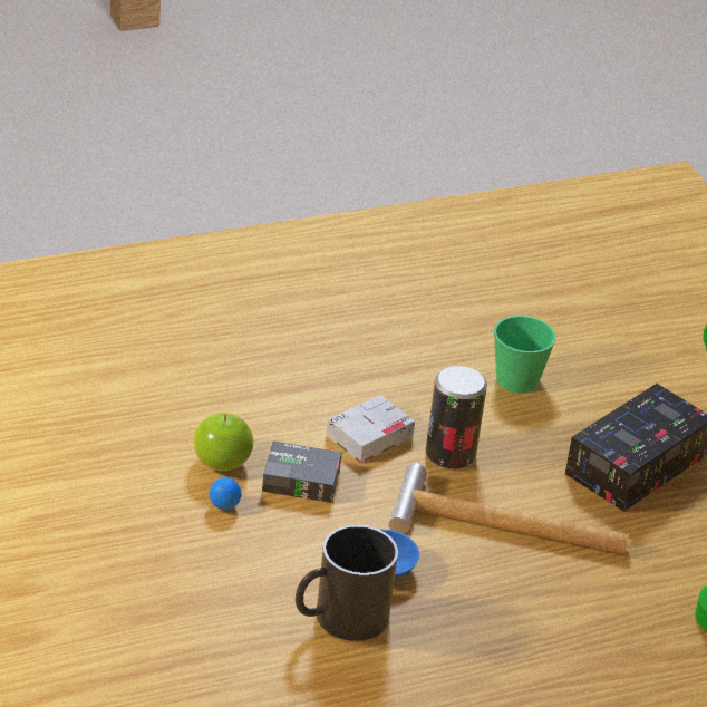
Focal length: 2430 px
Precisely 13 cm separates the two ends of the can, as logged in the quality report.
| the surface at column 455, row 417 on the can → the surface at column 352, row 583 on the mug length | 34 cm |
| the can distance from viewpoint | 298 cm |
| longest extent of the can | 13 cm |
